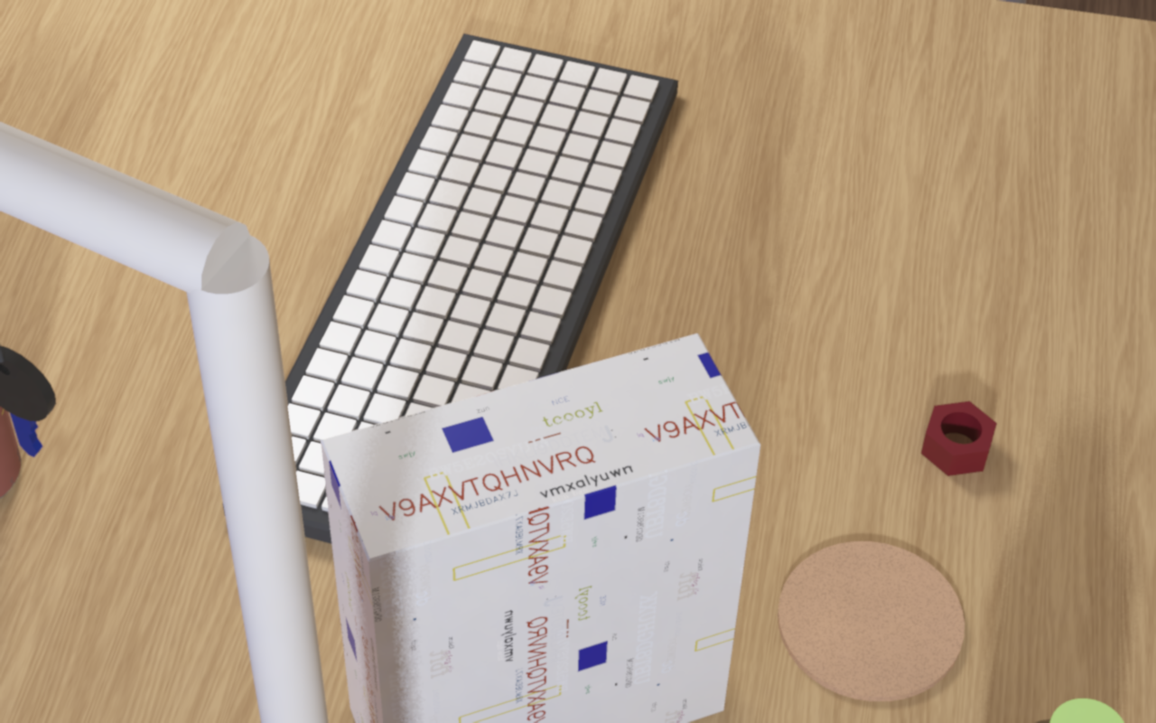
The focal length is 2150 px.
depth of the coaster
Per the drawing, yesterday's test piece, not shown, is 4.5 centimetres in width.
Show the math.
Physical span ≈ 8.7 cm
Opposite edges: (778, 621), (964, 621)
Apparent span = 964 − 778 = 186 px
Depth = focal length × physical span ÷ apparent span = 2150 × 8.7 ÷ 186 = 100.6 cm
